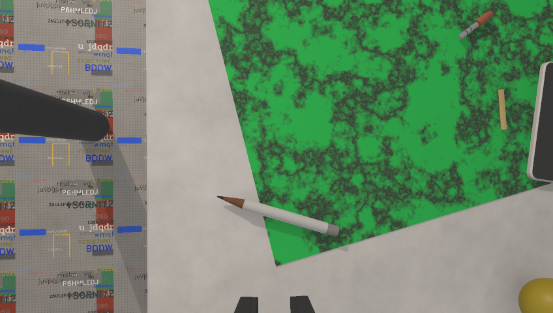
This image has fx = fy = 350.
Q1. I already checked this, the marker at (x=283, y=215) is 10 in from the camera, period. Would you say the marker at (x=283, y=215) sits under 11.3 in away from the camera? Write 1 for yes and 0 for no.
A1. 1

